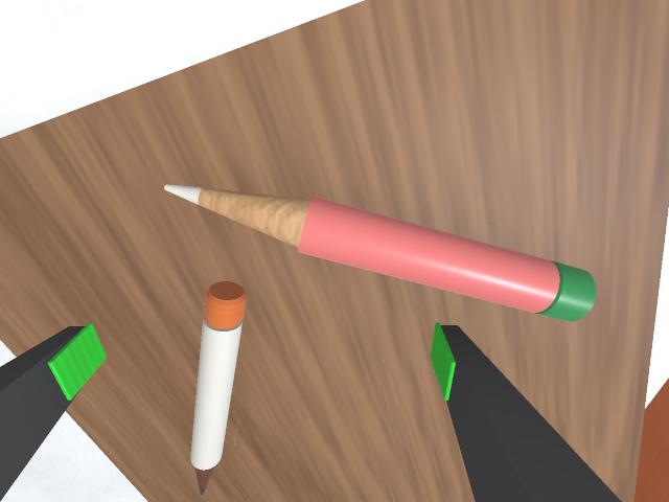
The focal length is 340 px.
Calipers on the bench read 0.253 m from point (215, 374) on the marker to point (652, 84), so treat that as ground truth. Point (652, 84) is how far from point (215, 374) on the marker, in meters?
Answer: 0.253 m
